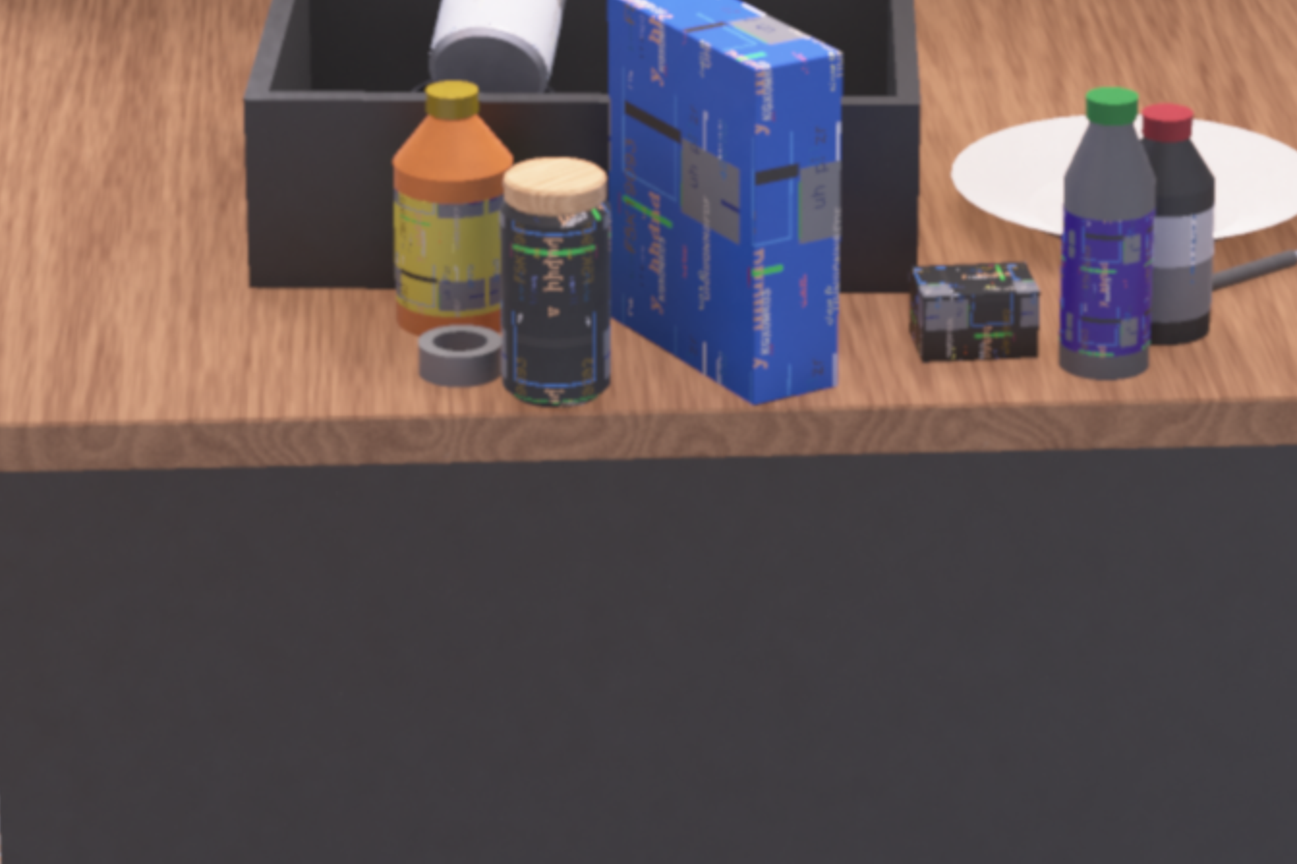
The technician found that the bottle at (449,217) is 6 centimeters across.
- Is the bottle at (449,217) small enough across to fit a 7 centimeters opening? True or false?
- True
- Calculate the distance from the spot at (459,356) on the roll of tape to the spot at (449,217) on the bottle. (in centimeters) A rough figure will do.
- 9 centimeters
